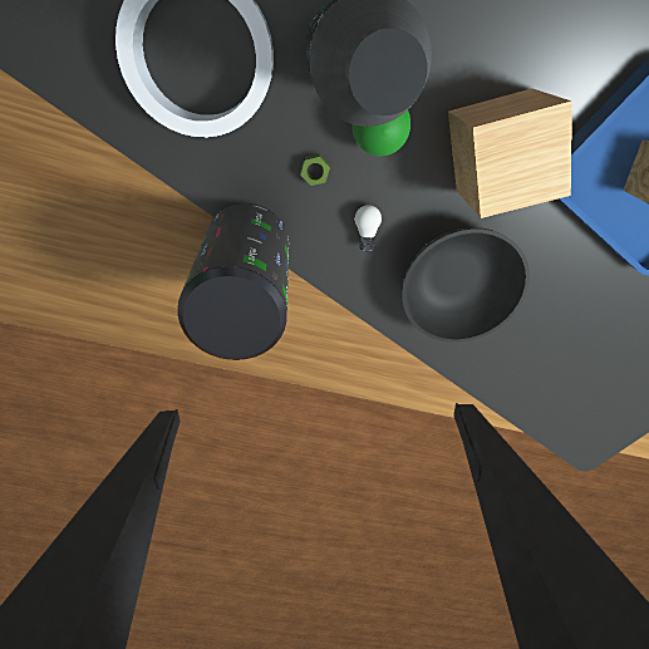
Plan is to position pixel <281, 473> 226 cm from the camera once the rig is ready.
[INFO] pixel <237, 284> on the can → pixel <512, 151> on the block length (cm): 19
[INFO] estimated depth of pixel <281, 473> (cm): 173
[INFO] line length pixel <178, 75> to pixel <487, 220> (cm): 25
